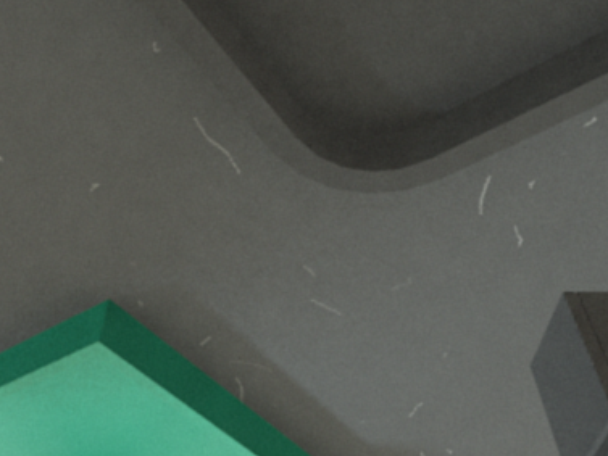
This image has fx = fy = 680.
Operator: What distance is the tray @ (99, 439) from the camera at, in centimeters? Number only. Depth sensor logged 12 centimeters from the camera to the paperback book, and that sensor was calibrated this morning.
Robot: 26.6
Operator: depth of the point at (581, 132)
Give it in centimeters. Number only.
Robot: 17.2
